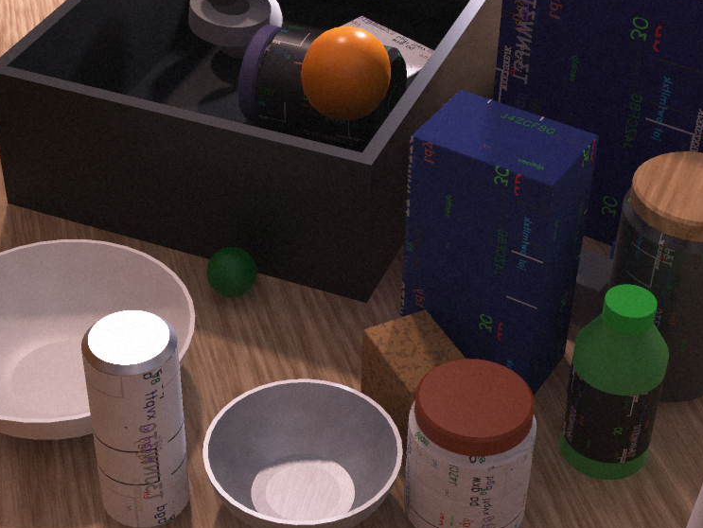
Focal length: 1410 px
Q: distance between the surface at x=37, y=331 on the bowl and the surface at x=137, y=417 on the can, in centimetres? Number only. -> 22
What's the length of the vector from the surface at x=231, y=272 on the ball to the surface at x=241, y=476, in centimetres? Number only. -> 18
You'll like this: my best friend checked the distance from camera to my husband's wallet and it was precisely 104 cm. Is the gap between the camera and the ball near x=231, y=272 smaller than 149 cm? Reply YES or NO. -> YES
